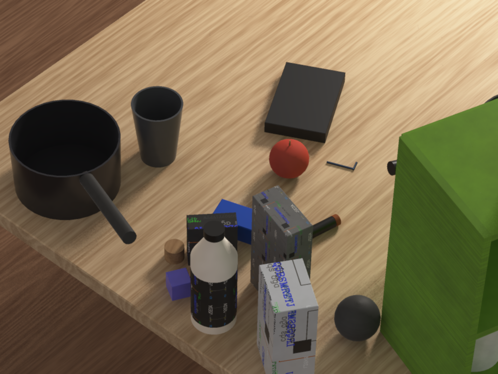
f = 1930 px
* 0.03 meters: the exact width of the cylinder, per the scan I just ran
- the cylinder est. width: 0.03 meters
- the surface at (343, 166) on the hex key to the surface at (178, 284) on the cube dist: 0.39 meters
